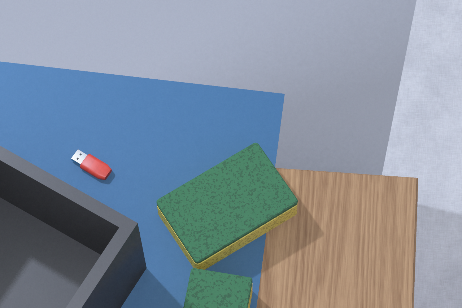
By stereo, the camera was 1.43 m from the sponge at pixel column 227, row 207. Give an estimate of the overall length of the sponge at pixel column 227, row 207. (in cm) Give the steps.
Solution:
Depth ≈ 143.0 cm (as stated)
Endpoints: (174, 238), (280, 175)
Span in the image = √((280 - 174)² + (238 - 175)²) = 123 px
Focal length ≈ 1520 px
Actual span = depth · span in the image / focal length = 143.0 · 123 / 1520 = 11.6 cm
